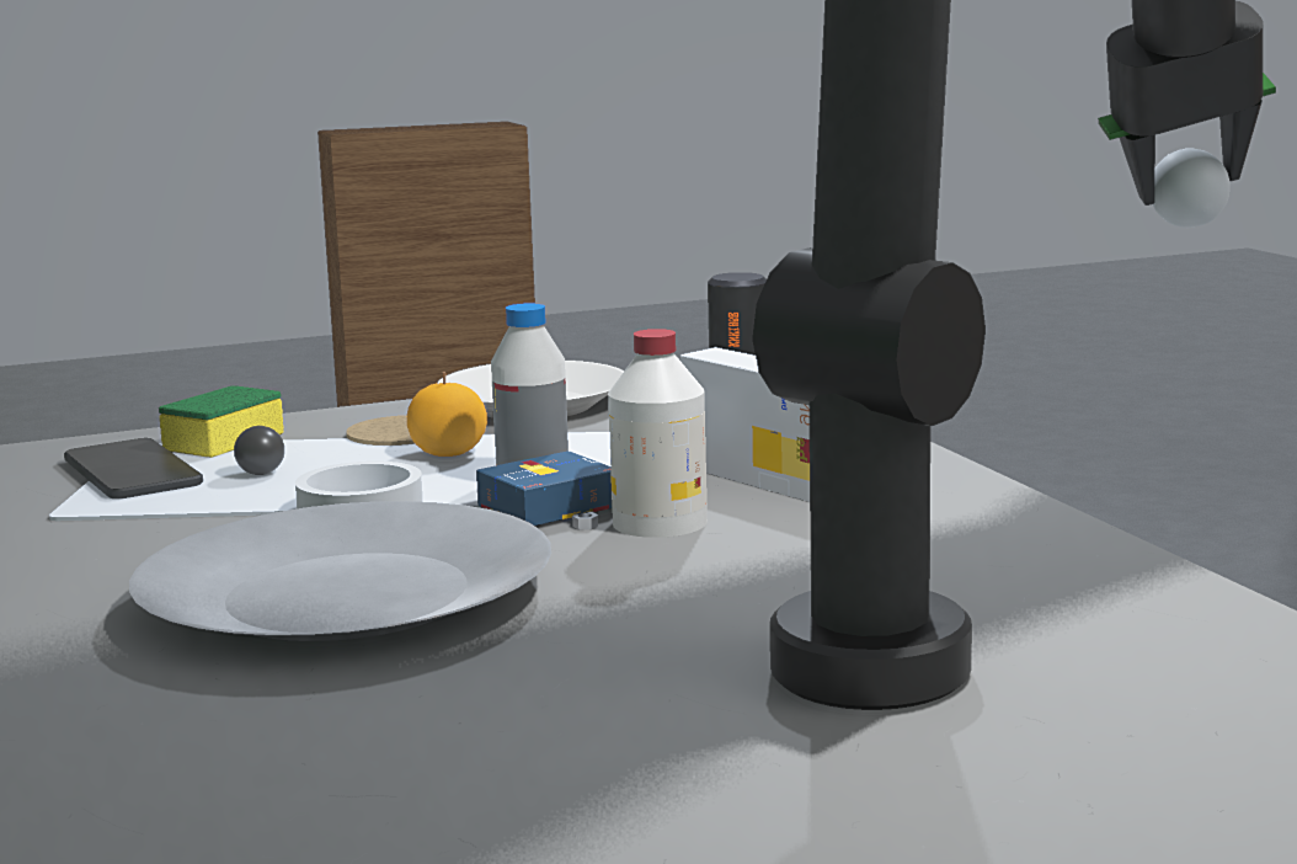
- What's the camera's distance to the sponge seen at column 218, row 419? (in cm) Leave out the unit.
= 149
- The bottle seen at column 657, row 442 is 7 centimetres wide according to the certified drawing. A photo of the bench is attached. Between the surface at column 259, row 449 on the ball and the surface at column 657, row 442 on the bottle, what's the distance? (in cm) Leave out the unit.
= 38
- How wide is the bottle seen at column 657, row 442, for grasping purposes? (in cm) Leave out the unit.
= 7
